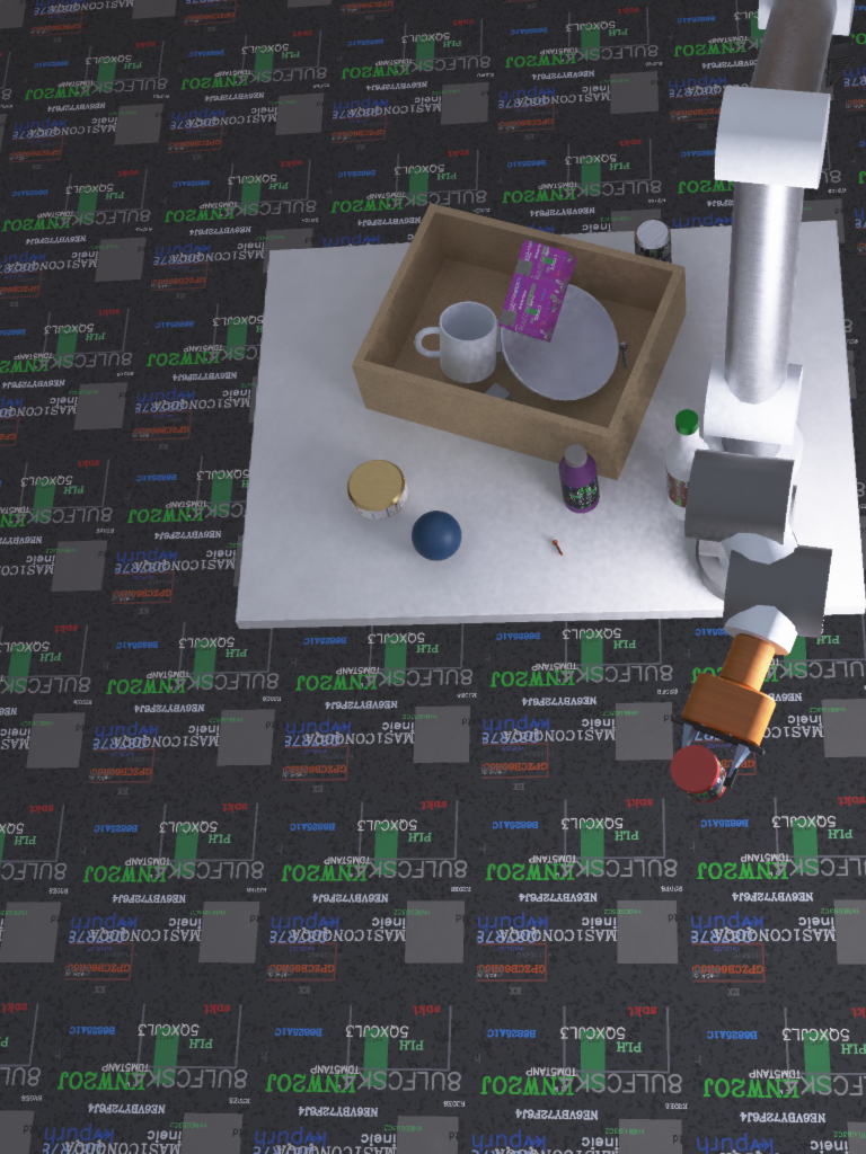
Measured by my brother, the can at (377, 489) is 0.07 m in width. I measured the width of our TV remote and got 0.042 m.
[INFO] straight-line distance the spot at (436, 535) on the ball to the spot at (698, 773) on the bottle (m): 0.53
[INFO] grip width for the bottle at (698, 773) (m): 0.04
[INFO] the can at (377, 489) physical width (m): 0.07
